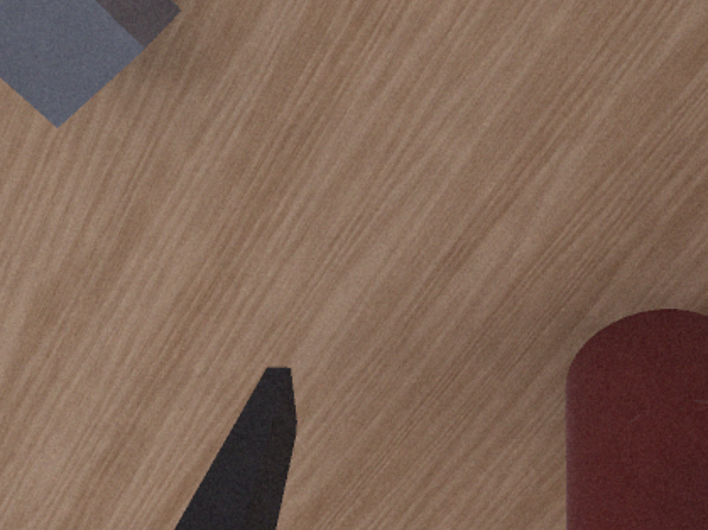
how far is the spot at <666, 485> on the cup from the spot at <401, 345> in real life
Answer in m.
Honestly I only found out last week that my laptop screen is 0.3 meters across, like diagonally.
0.1 meters or so.
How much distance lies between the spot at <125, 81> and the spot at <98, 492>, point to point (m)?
Just about 0.16 meters.
